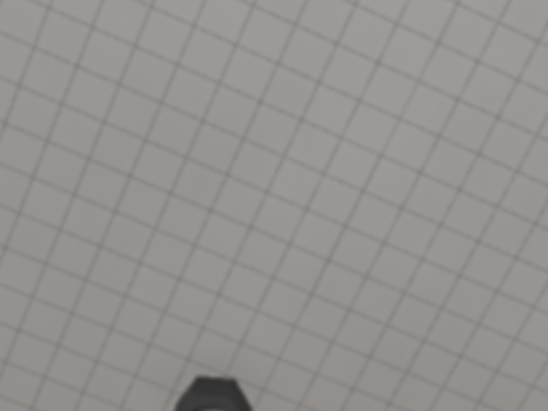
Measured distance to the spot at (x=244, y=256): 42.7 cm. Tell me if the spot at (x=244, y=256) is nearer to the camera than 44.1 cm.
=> yes
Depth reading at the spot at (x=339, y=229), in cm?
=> 41.8
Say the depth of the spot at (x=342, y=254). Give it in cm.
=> 42.2
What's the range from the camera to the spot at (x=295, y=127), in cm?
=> 40.5
